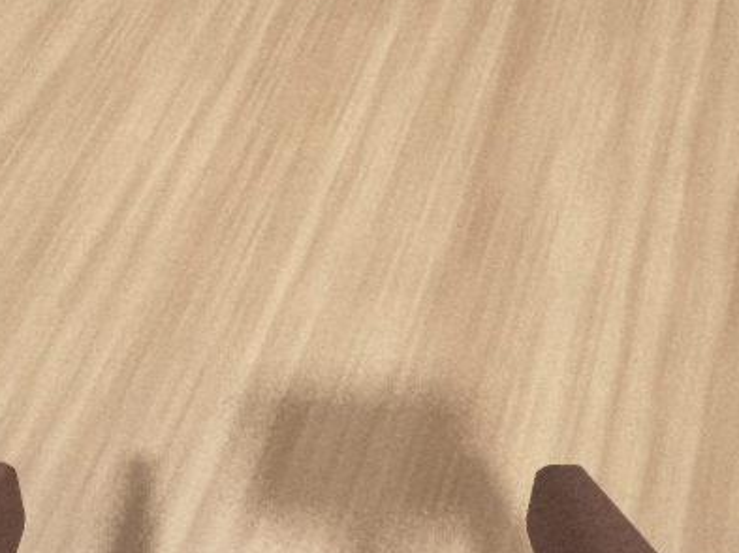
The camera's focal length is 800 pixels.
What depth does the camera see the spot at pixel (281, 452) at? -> The camera is 23.2 centimeters from the spot at pixel (281, 452).
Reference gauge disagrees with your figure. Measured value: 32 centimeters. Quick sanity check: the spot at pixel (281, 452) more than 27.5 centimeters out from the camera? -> Yes.
